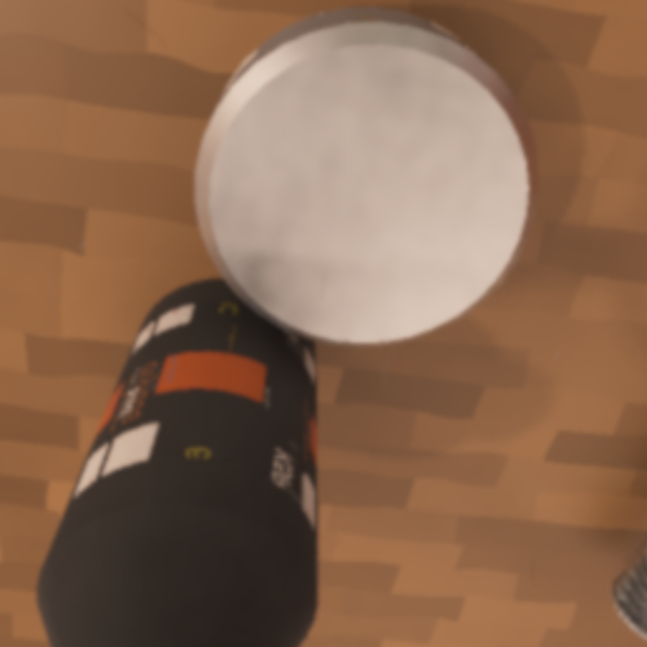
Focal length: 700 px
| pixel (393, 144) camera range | 158 millimeters |
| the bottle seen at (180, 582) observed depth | 132 millimeters |
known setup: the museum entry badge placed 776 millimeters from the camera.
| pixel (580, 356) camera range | 233 millimeters |
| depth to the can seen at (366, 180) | 162 millimeters |
